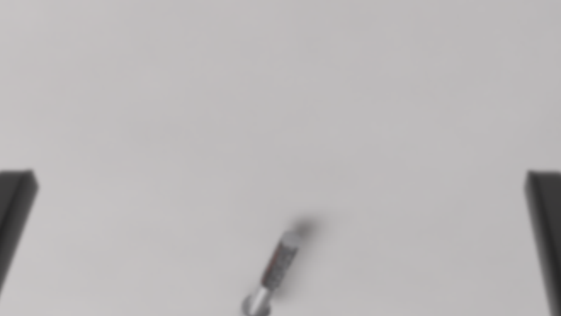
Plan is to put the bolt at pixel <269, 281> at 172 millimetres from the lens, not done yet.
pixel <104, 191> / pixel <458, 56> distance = 101 millimetres
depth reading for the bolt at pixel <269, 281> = 231 millimetres
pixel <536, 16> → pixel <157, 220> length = 116 millimetres
